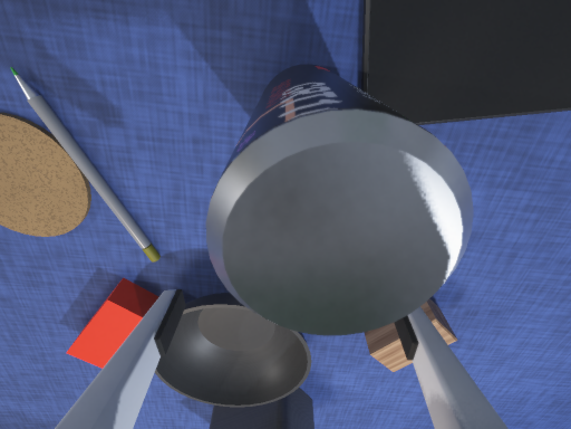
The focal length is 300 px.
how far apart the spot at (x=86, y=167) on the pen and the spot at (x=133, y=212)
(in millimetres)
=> ~40 mm
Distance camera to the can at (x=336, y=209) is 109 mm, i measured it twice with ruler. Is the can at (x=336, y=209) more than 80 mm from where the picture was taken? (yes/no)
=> Yes
